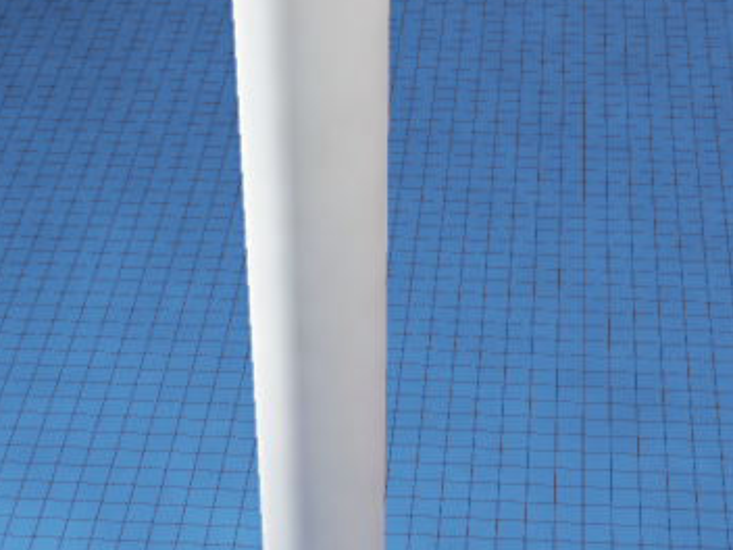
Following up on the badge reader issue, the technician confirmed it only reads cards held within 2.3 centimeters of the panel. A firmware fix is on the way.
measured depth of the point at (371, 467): 86.7 centimeters
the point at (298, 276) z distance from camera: 78 centimeters
